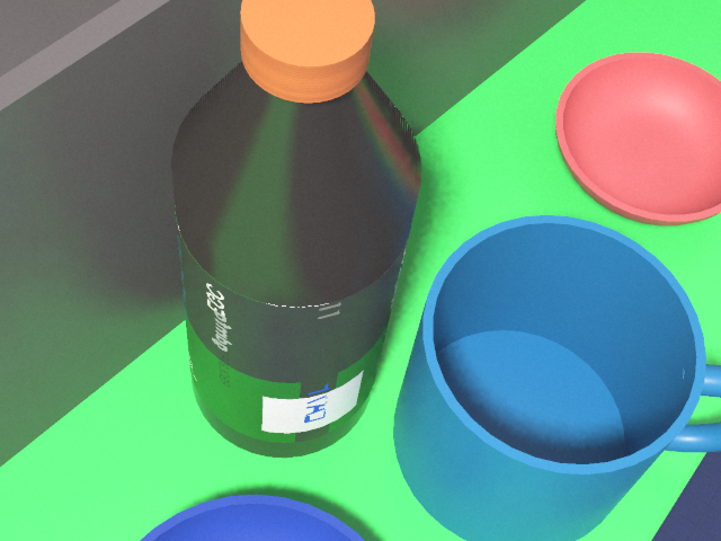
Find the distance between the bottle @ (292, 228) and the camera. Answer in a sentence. I'd estimate 29.3 cm.
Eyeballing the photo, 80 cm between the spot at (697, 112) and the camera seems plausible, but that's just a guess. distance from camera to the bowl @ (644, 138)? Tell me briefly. Close to 49.5 cm.
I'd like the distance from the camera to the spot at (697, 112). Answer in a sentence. I'd say 49.6 cm.
